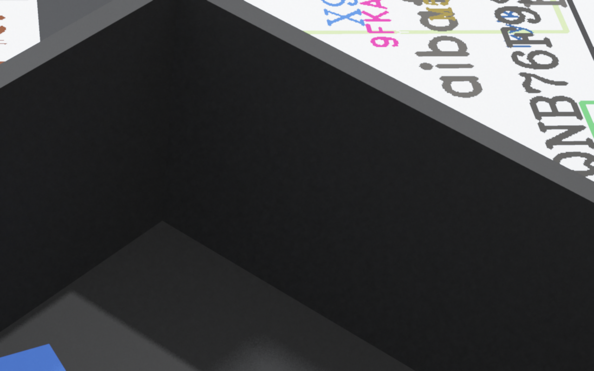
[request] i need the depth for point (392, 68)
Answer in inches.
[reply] 37.4 in
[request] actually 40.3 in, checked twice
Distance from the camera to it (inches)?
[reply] 40.3 in
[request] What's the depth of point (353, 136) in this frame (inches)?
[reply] 31.6 in
